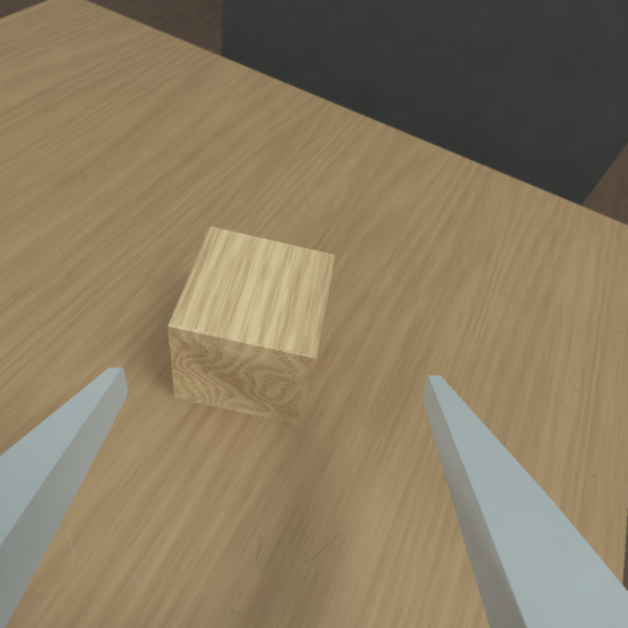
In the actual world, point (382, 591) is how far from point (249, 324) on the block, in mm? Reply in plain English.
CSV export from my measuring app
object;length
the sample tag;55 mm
About 113 mm apart.
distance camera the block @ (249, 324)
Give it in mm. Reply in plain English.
192 mm, roughly.
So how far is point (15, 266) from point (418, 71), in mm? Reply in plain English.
I get 533 mm.
